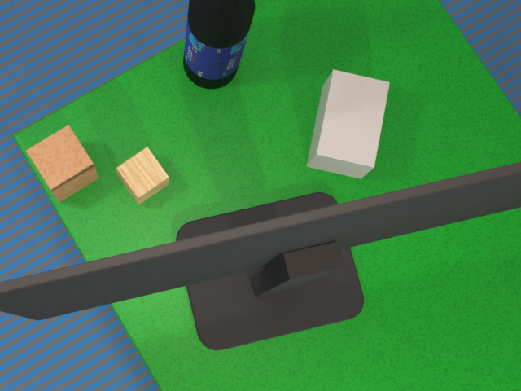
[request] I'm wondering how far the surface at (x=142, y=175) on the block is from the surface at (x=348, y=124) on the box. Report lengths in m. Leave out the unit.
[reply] 0.268
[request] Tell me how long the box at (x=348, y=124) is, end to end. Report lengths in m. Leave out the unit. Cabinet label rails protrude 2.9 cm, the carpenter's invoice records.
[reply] 0.129
